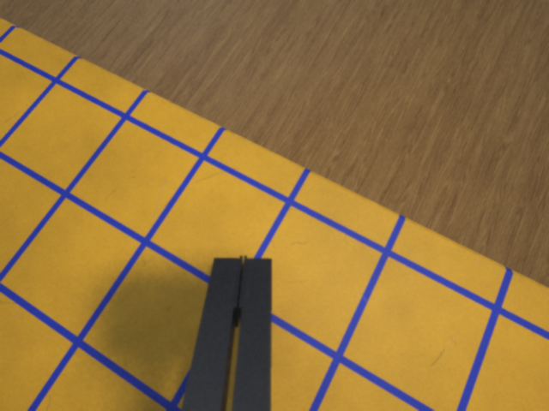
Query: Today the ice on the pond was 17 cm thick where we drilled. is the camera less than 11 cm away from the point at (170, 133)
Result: No.
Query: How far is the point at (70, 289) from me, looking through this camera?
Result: Roughly 14 cm.
